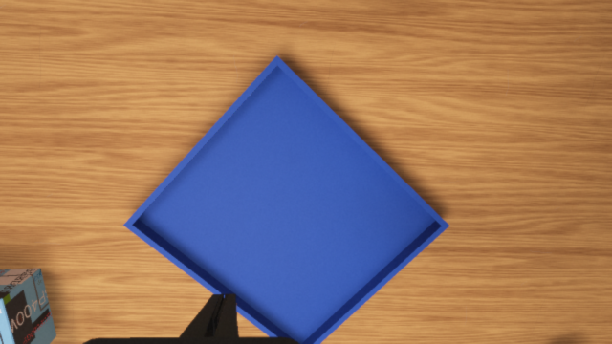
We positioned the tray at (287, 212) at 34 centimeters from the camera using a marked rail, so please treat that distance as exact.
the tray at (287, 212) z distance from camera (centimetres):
34
